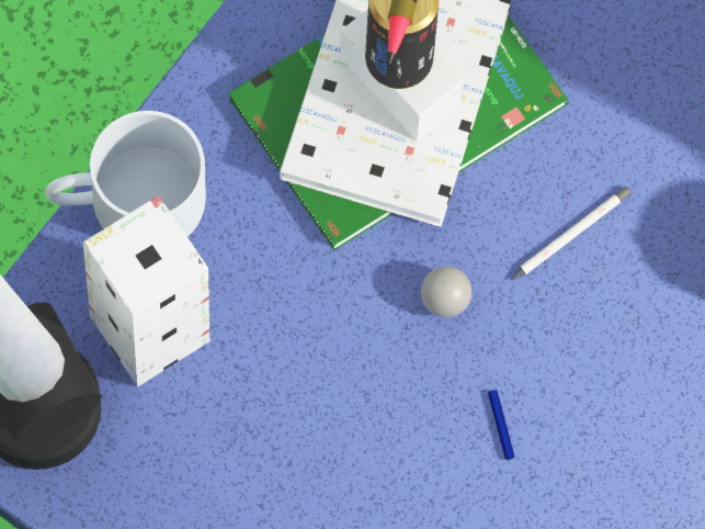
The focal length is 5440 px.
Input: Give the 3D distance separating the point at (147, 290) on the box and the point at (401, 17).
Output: 0.28 m
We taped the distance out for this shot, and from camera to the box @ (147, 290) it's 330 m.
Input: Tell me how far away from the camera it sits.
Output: 330 m can't be right. It looks like about 4.06 m.
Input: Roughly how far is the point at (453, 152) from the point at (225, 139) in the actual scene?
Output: 0.18 m
